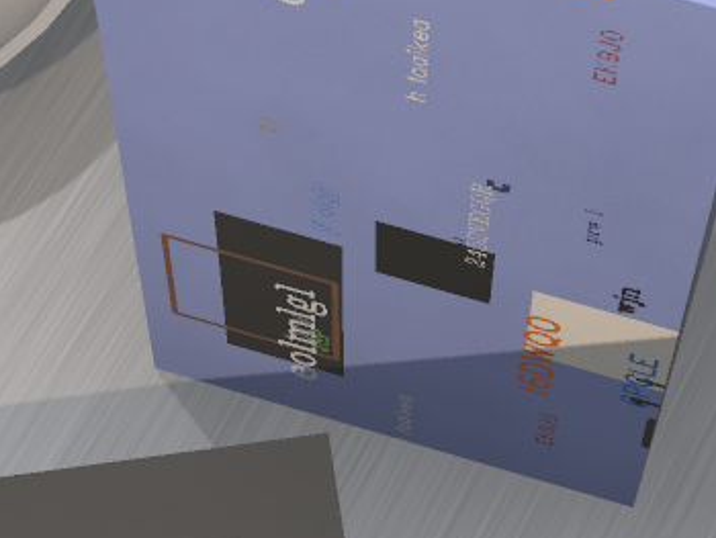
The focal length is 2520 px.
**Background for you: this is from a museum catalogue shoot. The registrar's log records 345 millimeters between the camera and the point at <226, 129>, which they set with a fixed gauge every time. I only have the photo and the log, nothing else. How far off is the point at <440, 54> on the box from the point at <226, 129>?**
I get 45 millimeters.

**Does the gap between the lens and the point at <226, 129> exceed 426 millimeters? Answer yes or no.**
No

